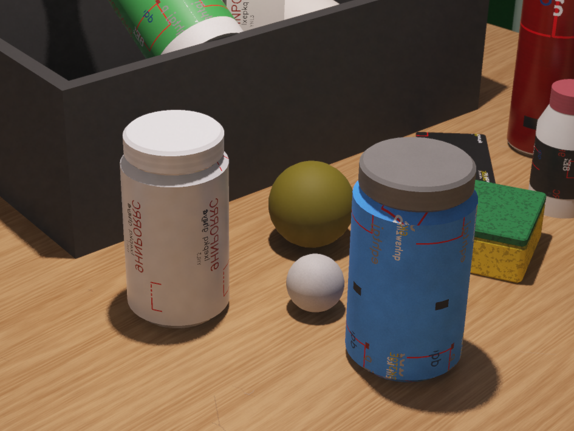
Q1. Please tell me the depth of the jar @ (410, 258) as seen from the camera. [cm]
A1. 61.6 cm.

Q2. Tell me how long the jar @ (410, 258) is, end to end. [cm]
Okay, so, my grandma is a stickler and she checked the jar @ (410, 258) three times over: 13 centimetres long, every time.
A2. 13 cm.

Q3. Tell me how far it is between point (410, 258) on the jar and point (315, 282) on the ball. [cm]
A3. 9.4 cm.

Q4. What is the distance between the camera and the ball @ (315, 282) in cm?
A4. 68.1 cm.

